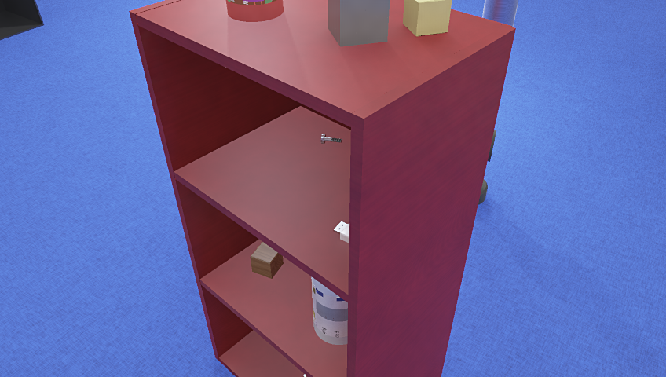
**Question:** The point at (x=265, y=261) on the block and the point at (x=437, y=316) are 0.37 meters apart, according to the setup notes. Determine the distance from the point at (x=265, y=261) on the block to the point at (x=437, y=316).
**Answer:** 0.37 meters.

